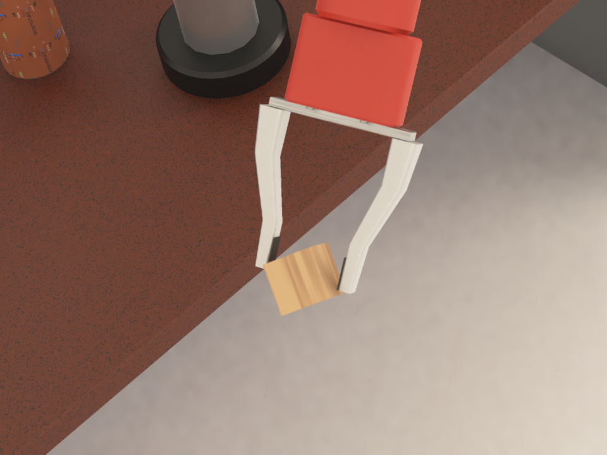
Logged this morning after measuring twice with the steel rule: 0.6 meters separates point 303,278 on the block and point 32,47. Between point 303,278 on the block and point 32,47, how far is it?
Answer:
0.6 meters
